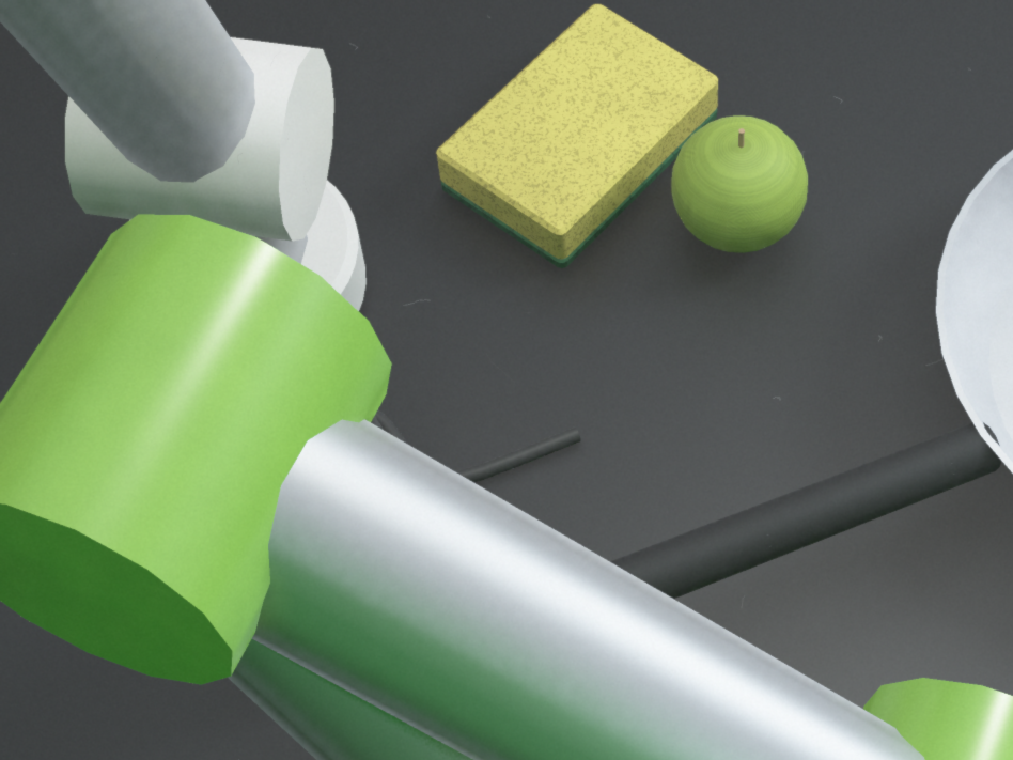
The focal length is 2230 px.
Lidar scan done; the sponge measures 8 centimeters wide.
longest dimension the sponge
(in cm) 12 centimeters
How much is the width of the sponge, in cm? 8 centimeters
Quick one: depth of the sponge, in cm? 101 centimeters
